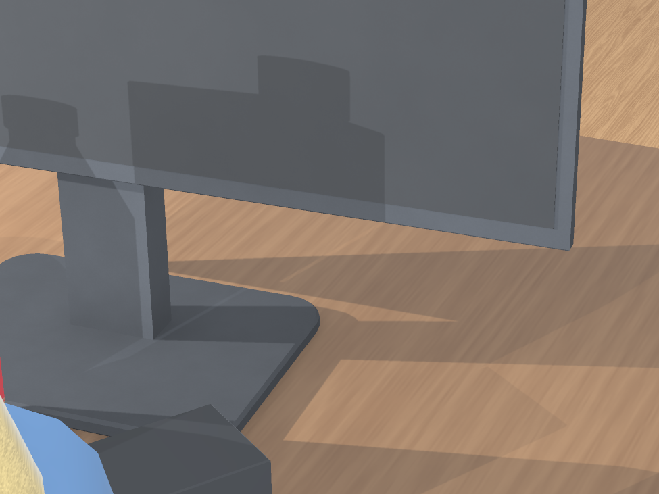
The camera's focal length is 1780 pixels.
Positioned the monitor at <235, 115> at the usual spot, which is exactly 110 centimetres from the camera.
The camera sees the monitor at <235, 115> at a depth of 110 centimetres.
